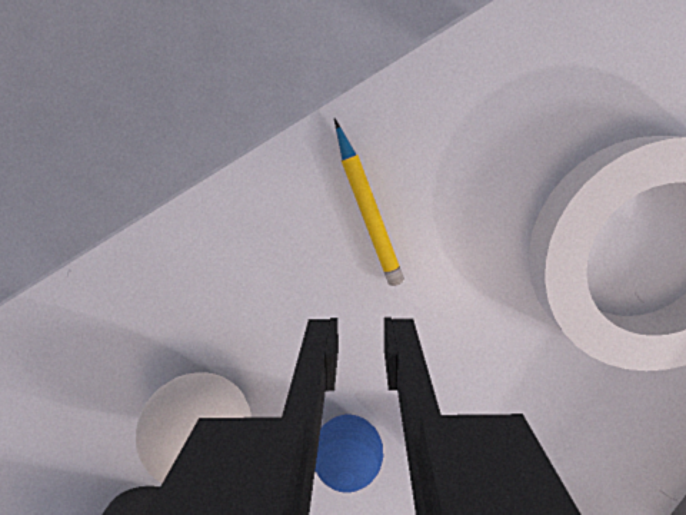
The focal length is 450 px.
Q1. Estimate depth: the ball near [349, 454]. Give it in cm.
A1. The camera is 23.3 centimetres from the ball near [349, 454].

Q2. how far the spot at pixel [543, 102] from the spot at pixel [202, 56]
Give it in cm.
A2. Estimated: 102.2 centimetres.

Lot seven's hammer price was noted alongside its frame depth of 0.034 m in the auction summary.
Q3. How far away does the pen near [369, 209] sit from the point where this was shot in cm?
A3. 22.3 centimetres or so.

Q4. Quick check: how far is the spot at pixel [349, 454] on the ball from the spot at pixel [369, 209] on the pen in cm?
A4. That's roughly 12.6 centimetres.

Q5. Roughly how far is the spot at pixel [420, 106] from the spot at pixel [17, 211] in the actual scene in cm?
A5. Roughly 130.2 centimetres in a straight line.

